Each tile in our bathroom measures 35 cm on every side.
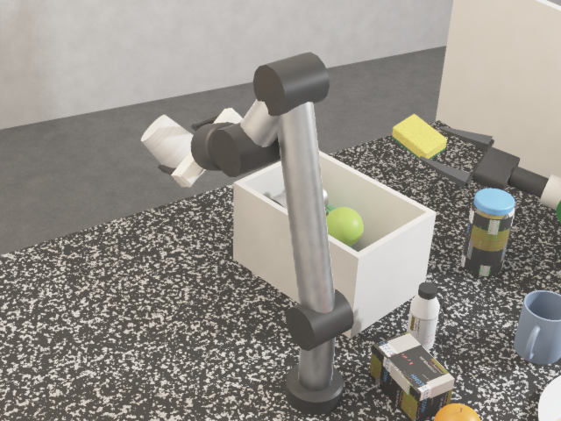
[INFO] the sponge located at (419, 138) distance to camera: 173 cm.
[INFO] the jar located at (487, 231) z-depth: 158 cm.
